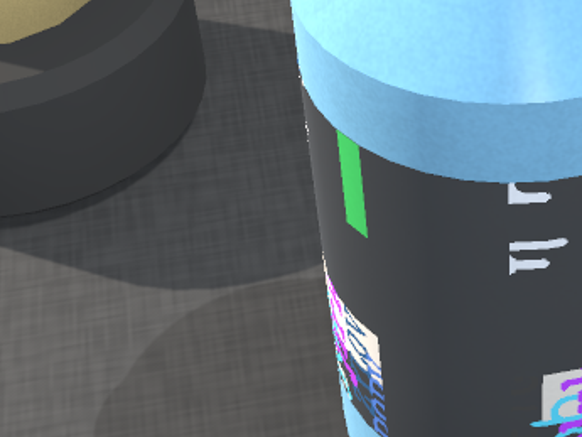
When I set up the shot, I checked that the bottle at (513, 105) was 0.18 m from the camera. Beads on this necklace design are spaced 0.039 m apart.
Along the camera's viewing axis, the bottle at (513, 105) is 0.18 m out.
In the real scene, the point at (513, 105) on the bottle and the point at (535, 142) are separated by 0.007 m, point to point.
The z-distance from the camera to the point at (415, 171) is 0.193 m.
